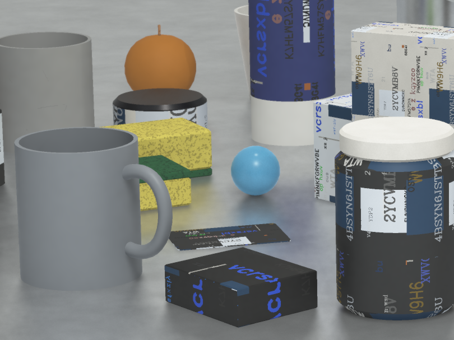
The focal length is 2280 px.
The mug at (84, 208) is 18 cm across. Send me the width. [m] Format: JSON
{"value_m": 0.18}
